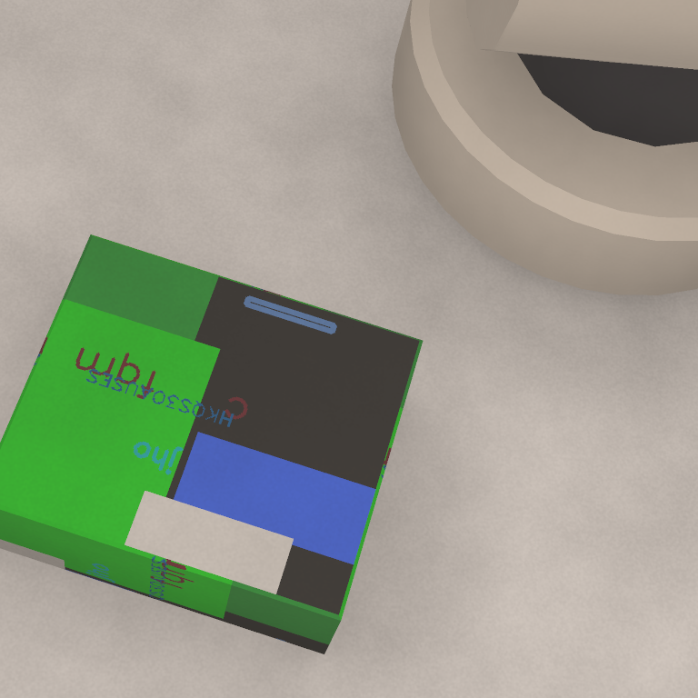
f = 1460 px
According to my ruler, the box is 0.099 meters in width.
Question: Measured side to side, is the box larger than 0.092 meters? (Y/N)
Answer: Y.

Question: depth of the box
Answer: 0.391 meters.

